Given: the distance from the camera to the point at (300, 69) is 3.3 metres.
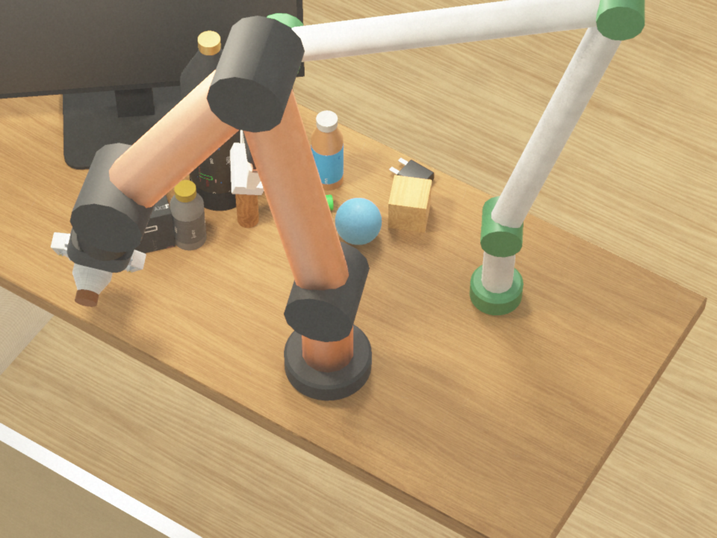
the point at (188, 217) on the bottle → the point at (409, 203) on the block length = 0.35 metres
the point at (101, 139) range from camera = 3.33 metres
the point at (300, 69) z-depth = 3.3 metres
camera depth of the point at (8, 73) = 3.24 metres
